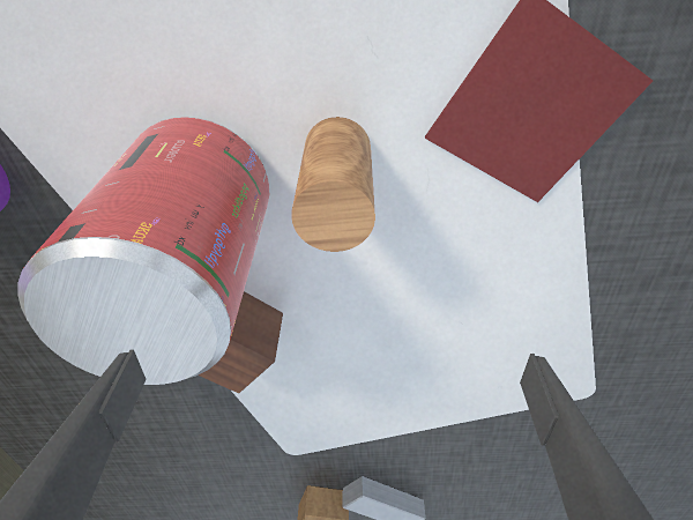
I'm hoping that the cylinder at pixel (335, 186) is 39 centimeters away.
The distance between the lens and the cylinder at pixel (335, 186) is 18.1 centimeters.
